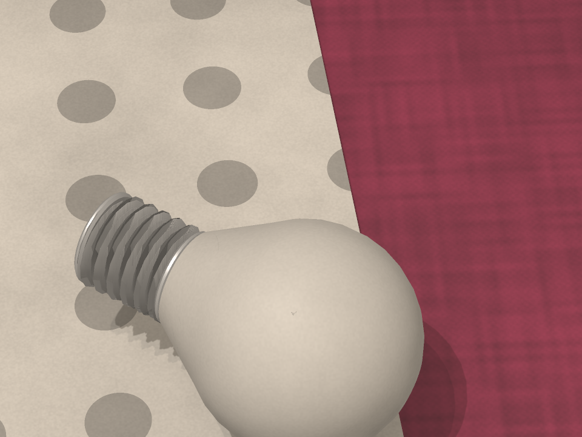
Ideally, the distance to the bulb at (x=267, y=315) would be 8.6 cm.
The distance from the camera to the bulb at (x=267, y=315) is 40.8 cm.
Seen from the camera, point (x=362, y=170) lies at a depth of 50.7 cm.
